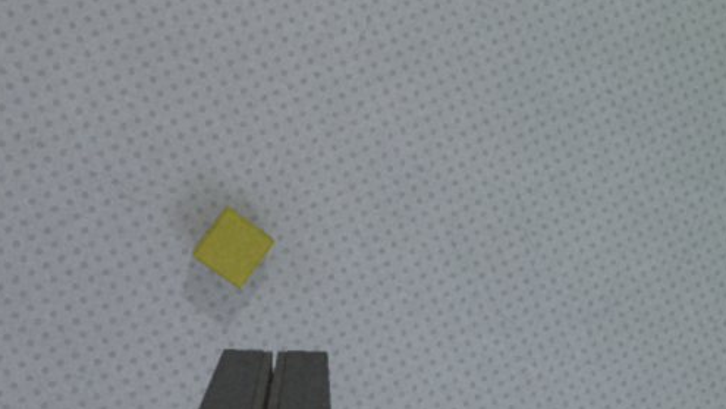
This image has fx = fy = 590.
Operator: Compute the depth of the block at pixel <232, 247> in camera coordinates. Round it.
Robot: About 31 centimetres
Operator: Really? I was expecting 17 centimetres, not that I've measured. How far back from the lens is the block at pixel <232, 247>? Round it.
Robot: About 31 centimetres
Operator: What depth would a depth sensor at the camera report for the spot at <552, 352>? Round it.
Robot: About 40 centimetres
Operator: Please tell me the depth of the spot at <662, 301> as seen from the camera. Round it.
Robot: About 42 centimetres
